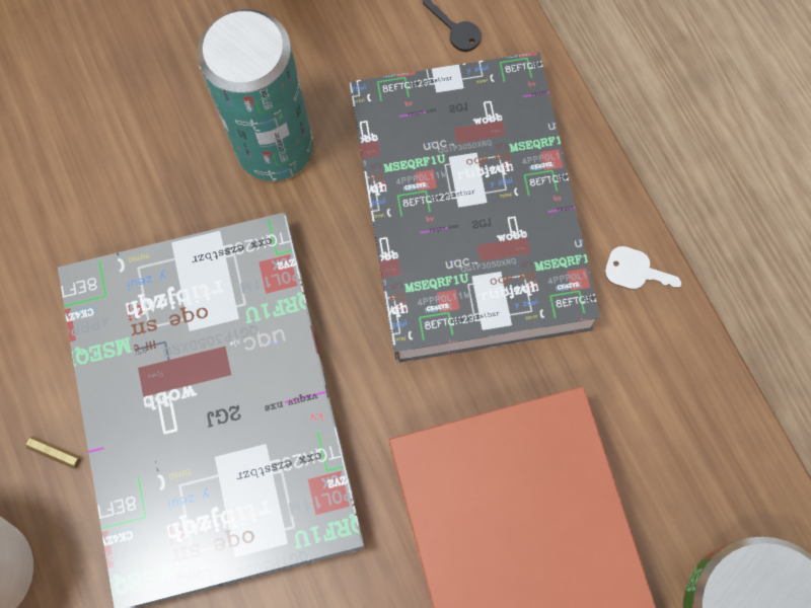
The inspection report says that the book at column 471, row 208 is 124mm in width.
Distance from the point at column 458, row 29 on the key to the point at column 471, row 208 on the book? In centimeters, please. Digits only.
14.3
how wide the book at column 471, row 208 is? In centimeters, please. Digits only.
12.4
